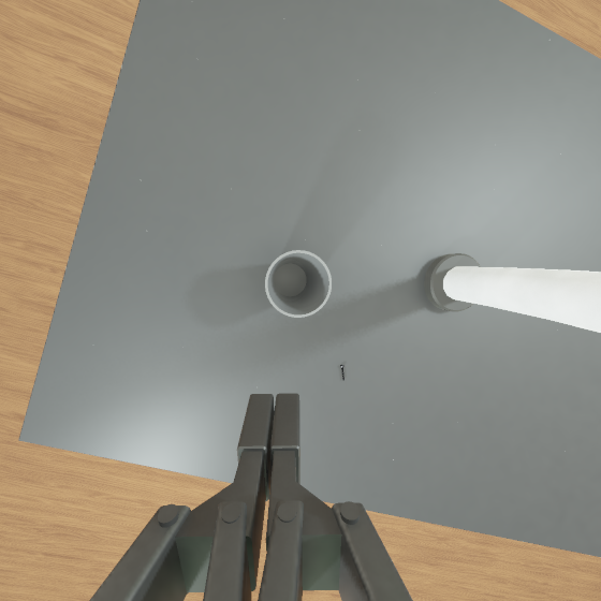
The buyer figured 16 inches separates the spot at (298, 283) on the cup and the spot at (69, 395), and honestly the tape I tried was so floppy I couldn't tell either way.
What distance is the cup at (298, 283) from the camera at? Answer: approximately 17.1 inches
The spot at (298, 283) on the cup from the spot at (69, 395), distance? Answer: approximately 14 inches
